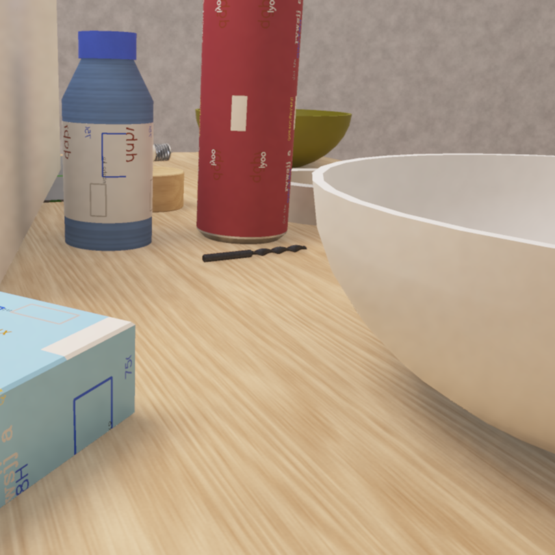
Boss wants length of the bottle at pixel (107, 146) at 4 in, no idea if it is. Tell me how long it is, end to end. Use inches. I make the bottle at pixel (107, 146) about 4.3 in.
